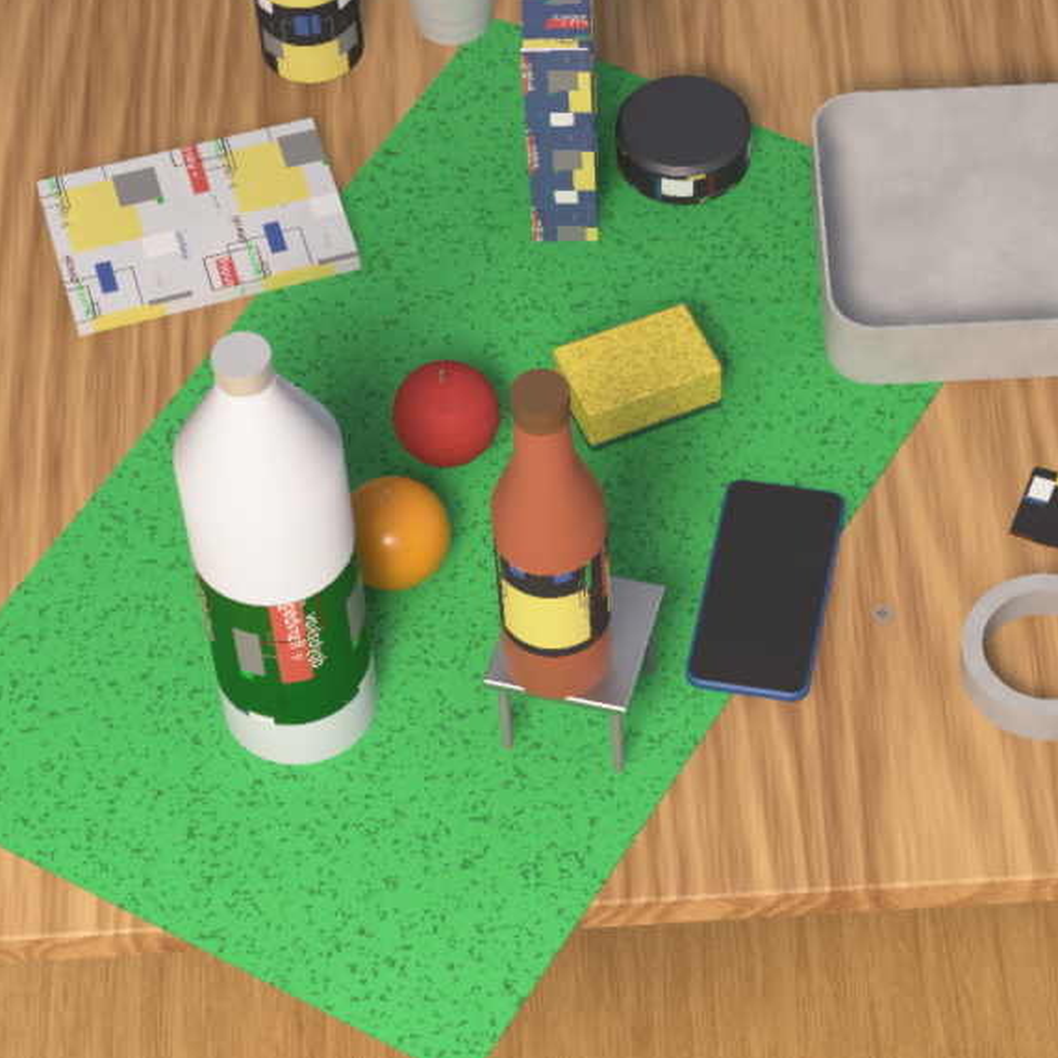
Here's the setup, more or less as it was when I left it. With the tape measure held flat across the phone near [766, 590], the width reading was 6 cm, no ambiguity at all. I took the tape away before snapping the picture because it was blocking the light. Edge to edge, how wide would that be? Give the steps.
Actual size ~ 6.0 cm (as stated)
No estimate is needed, so the answer is 6.0 cm.
